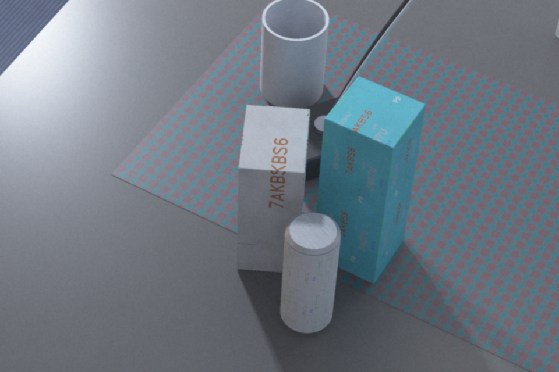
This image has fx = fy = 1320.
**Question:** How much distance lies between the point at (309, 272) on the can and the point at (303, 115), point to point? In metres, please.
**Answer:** about 0.17 metres

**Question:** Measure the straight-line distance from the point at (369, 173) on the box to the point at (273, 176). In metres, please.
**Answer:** about 0.09 metres

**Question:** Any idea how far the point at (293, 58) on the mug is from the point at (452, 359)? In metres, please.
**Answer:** about 0.39 metres

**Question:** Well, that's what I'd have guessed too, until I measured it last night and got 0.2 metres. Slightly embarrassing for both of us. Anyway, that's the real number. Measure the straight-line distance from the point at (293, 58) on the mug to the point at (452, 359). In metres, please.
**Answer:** 0.2 metres

